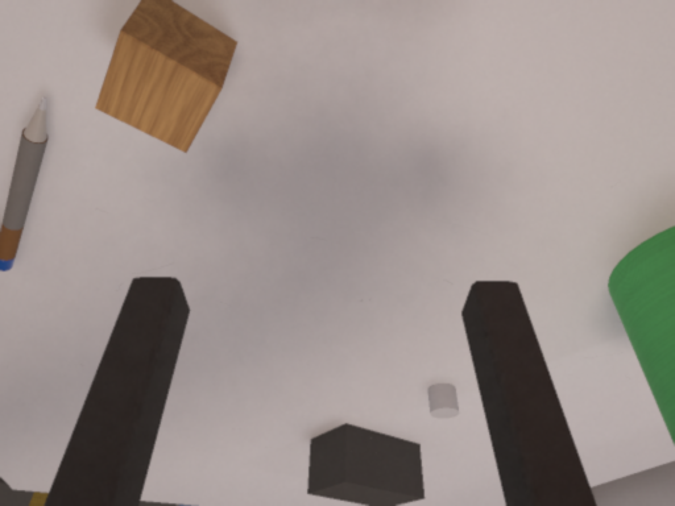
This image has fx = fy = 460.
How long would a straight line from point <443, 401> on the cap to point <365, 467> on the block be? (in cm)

10.9 cm

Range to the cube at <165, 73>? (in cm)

11.9 cm

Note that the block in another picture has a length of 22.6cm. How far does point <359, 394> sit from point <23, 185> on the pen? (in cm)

25.1 cm

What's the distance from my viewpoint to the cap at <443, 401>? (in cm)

31.4 cm

